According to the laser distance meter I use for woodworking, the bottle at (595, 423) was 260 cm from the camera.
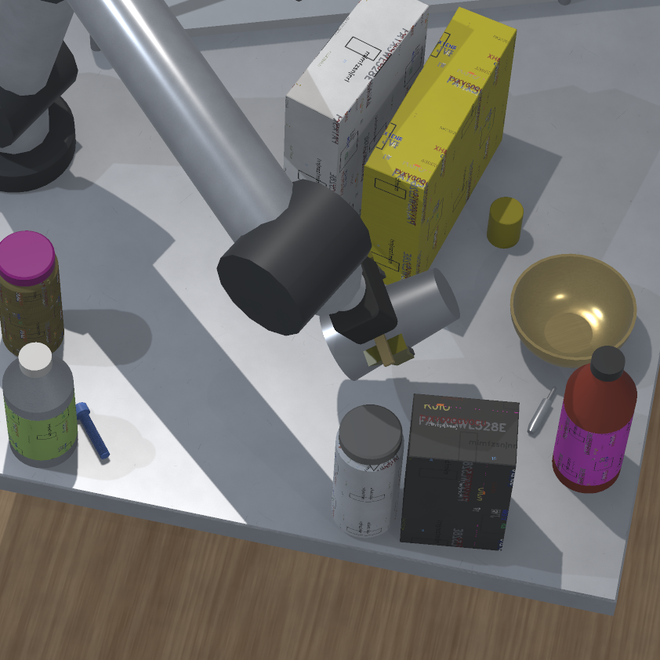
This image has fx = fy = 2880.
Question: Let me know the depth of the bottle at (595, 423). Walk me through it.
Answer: Distance from the camera = 260.0 cm (given)
No estimate is needed, so the answer is 260.0 cm.
